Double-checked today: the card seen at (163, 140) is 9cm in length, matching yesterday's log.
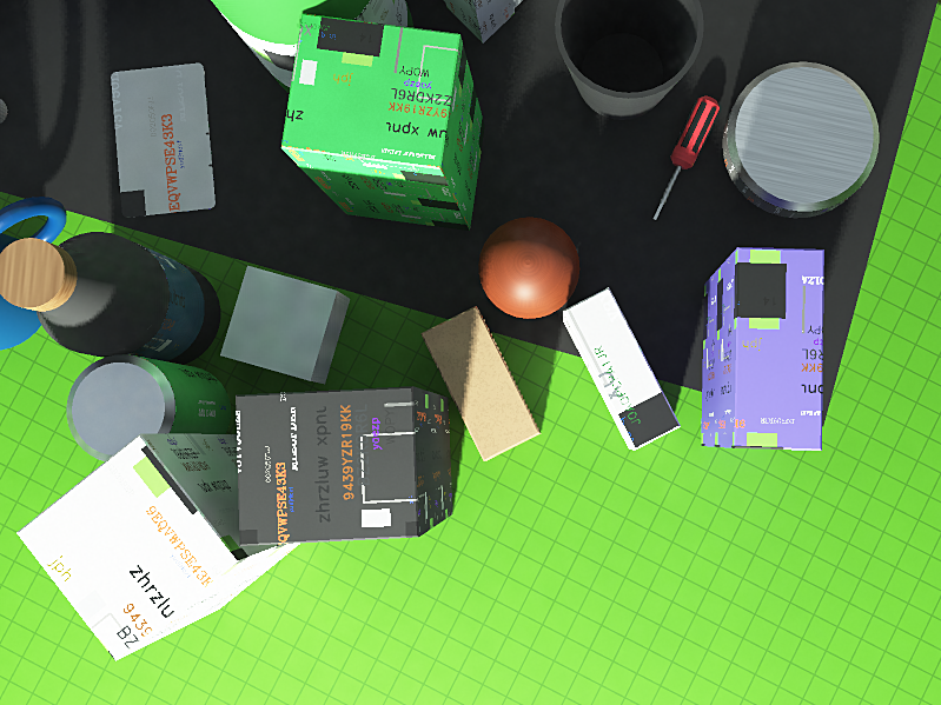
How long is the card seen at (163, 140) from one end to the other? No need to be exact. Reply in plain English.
Using the given value, 9cm.
